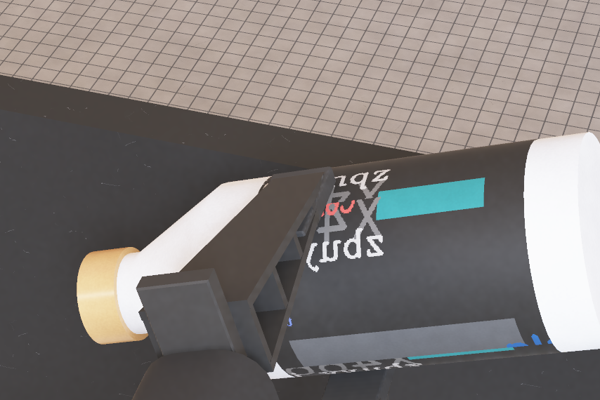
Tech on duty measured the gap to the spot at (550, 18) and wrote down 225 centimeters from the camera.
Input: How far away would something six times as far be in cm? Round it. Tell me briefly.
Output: That would be 1350 centimeters.
